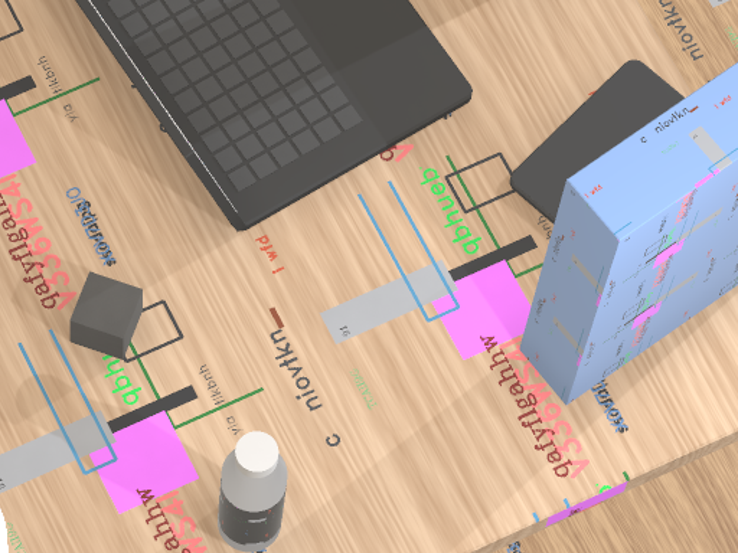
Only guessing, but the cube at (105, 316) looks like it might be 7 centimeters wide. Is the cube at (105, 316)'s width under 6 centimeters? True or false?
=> True.
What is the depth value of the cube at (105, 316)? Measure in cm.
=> 267
